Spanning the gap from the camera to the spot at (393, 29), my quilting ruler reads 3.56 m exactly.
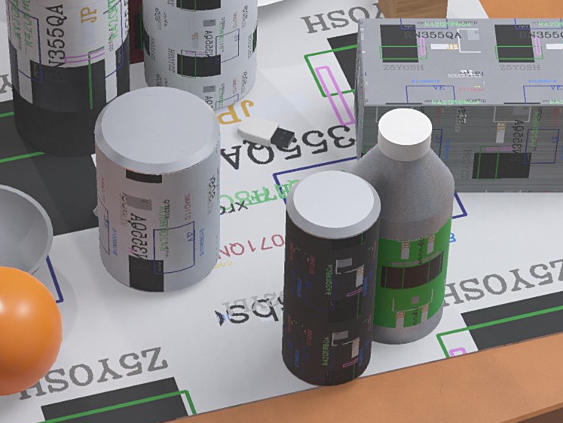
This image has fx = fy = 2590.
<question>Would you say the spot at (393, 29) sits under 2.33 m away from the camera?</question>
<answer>Nope.</answer>
